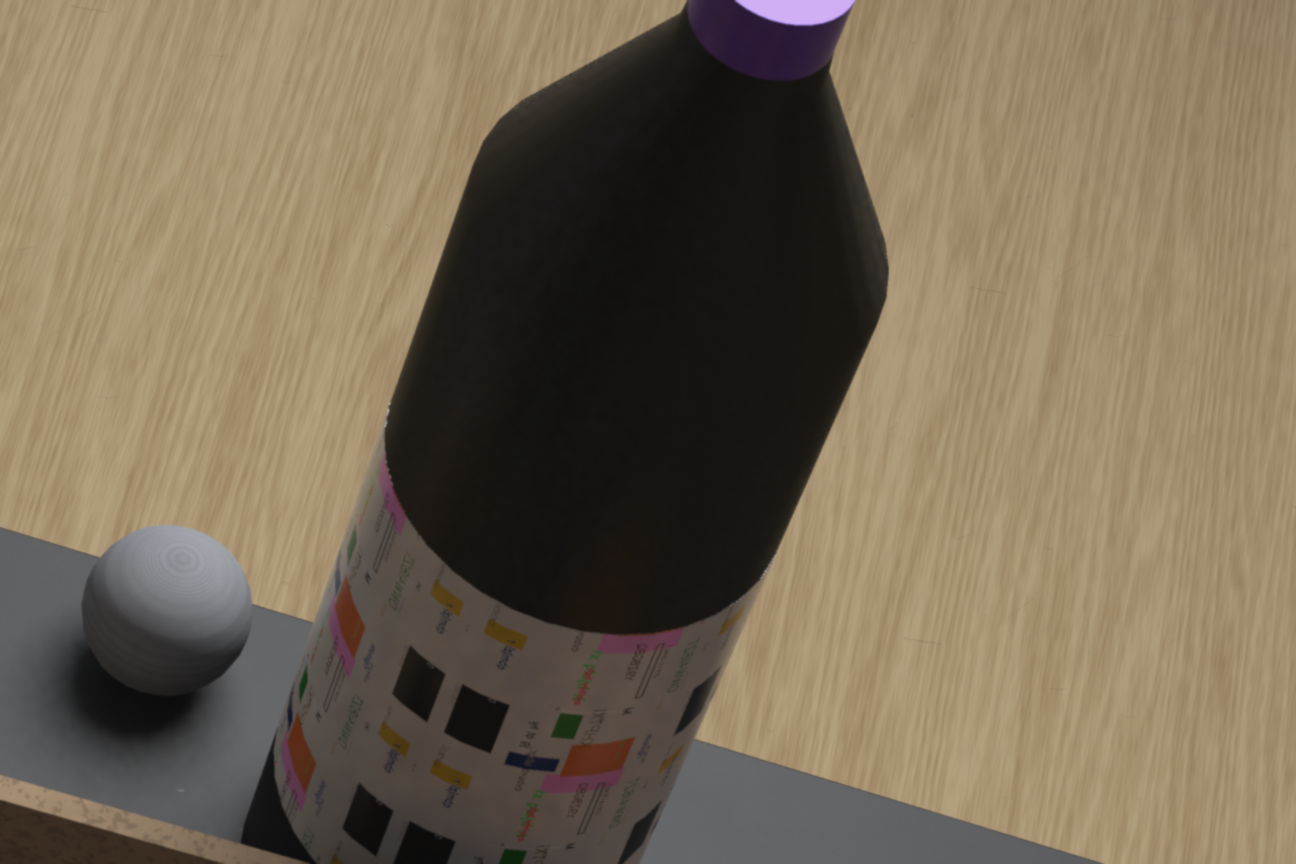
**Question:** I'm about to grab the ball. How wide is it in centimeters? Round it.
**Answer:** 4

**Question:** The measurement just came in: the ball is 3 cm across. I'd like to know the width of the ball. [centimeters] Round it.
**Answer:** 3

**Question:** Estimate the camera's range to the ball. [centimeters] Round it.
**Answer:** 99

